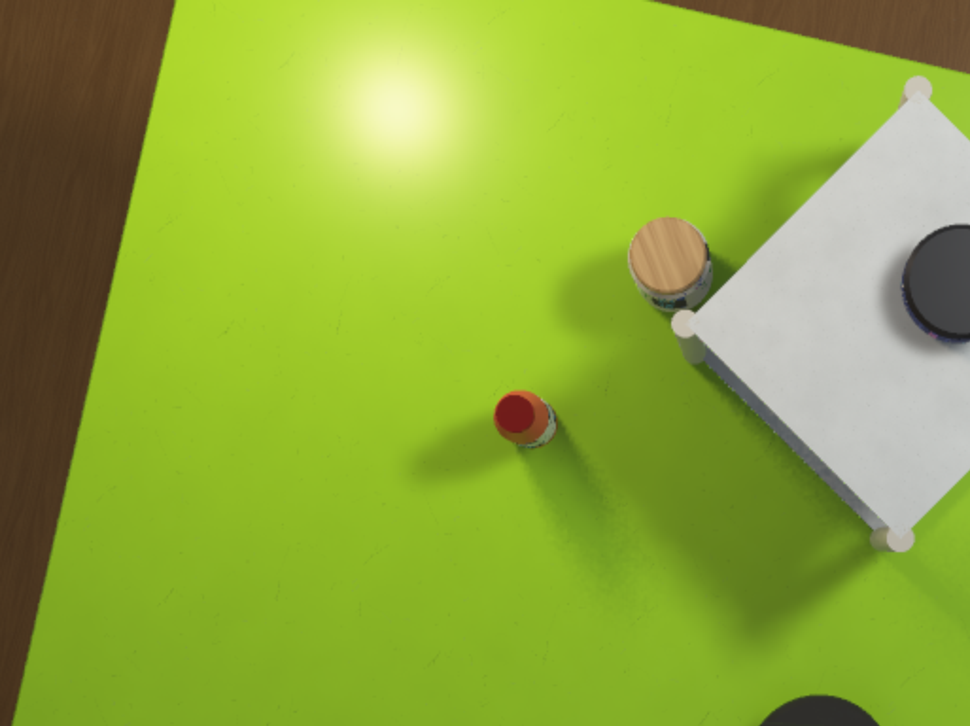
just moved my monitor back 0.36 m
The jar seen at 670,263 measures 0.07 m across.
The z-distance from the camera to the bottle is 1.66 m.
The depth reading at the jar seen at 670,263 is 1.67 m.
